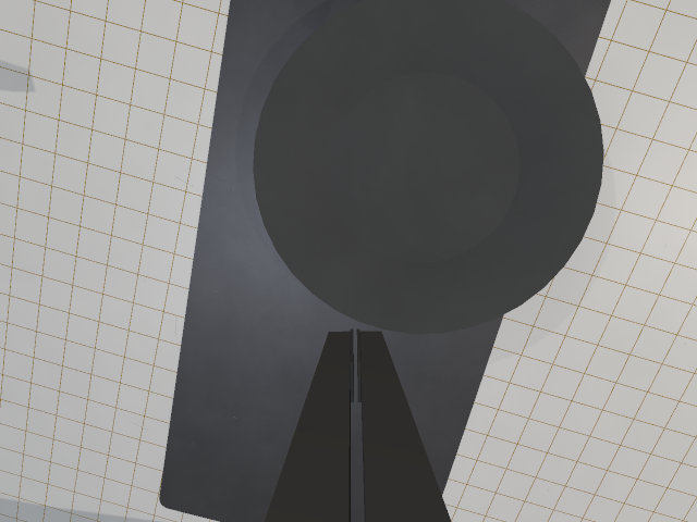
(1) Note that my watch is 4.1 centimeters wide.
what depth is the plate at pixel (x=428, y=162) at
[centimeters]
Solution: 33.8
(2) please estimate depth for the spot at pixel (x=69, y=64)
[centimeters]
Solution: 34.5
